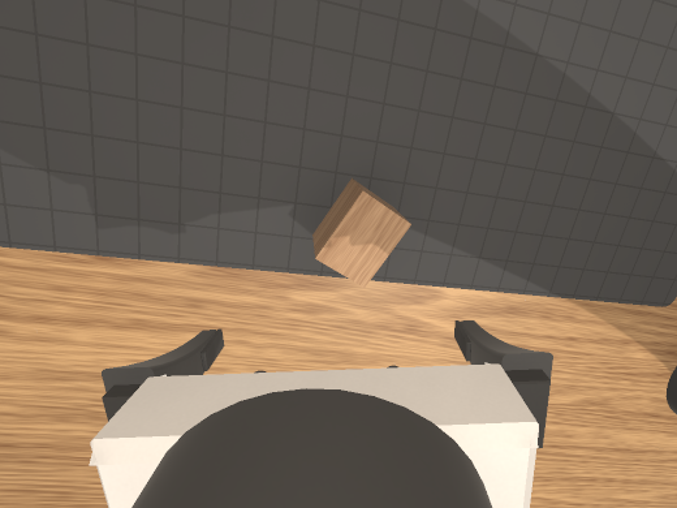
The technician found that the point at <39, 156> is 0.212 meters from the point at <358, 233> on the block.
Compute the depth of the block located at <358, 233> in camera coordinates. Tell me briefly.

Depth: 0.234 meters.

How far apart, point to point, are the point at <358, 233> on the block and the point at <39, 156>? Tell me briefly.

0.212 meters

